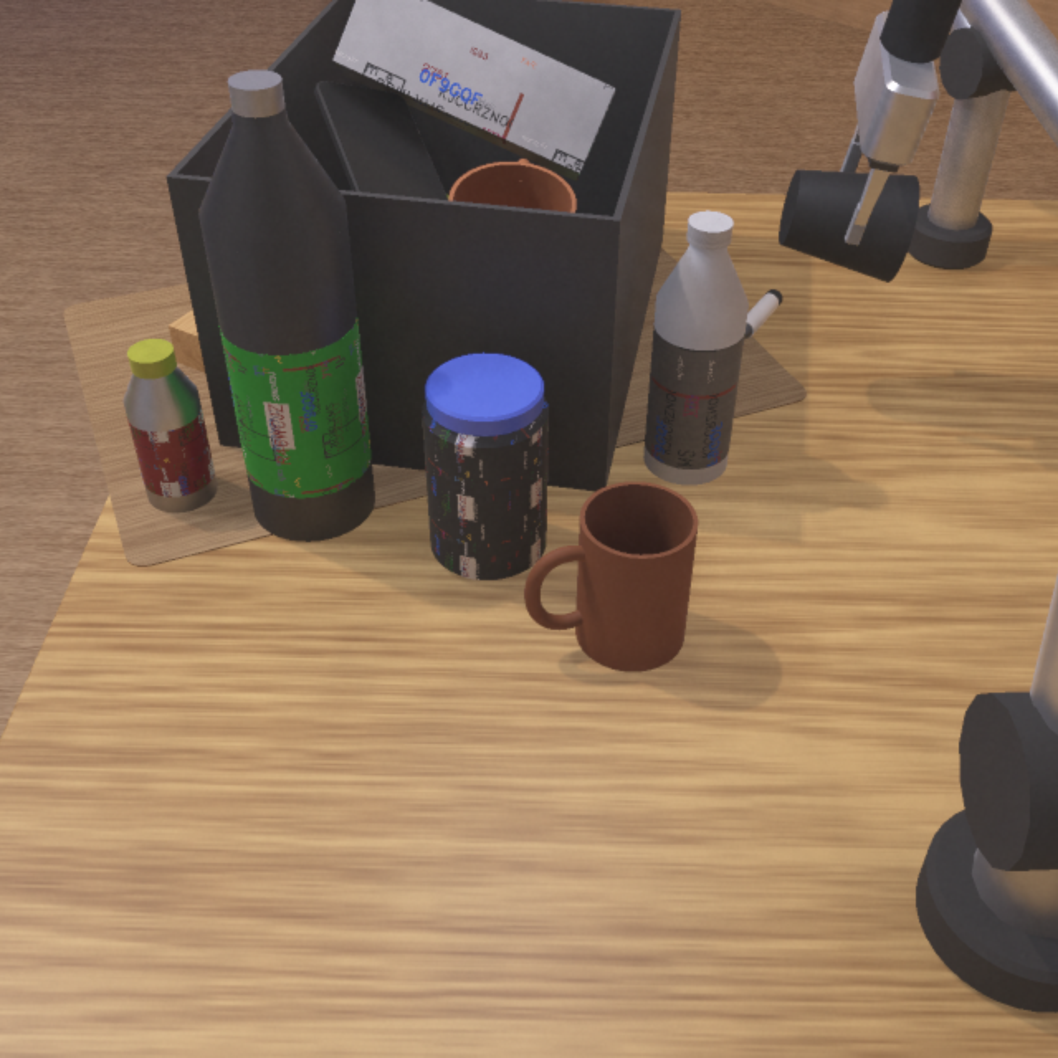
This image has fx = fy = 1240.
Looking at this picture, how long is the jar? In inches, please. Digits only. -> 5.9
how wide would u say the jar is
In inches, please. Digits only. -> 3
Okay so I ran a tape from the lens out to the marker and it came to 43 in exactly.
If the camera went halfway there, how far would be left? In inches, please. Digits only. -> 21.5
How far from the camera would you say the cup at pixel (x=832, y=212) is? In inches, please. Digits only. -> 35.6
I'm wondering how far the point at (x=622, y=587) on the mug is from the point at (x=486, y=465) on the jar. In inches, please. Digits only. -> 4.6
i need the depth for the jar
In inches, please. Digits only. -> 30.6
